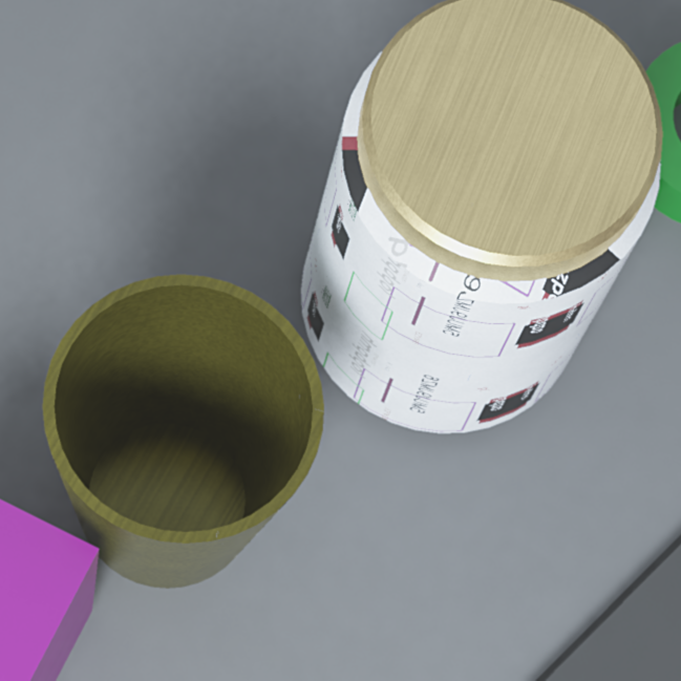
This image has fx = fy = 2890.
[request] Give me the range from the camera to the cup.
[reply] around 32.6 inches
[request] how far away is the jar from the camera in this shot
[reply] around 28 inches
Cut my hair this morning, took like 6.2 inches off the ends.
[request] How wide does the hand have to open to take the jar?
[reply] around 3.1 inches
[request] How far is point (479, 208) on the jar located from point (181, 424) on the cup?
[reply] around 5.9 inches
